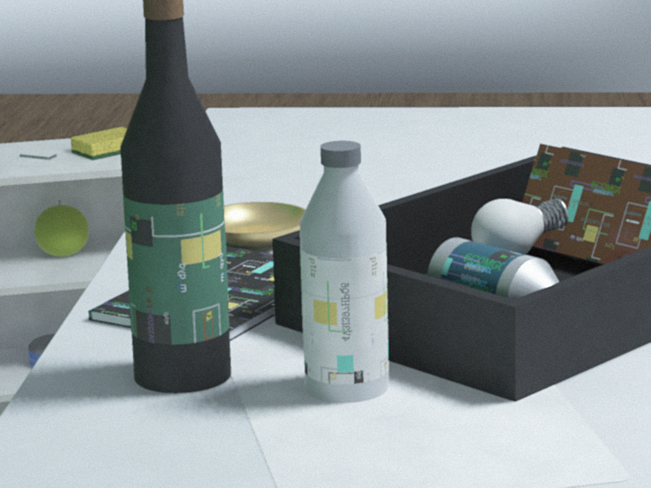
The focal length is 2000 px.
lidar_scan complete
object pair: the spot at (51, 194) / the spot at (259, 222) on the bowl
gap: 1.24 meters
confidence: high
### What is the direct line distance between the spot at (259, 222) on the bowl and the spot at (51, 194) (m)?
1.24

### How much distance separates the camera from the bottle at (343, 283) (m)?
1.47

